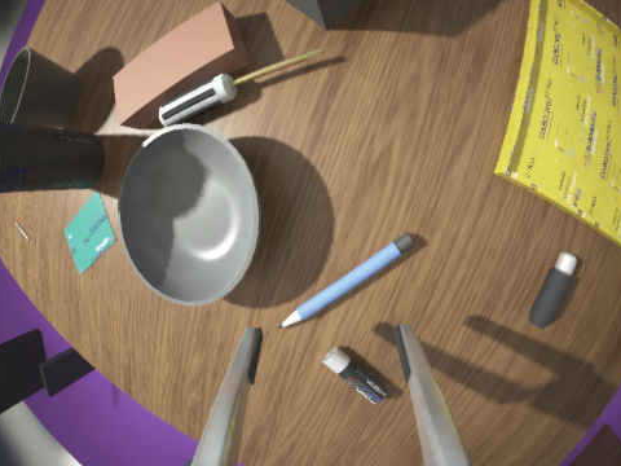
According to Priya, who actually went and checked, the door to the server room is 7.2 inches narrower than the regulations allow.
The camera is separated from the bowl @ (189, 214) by 7.8 inches.
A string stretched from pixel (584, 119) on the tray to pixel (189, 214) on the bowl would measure 11.6 inches.
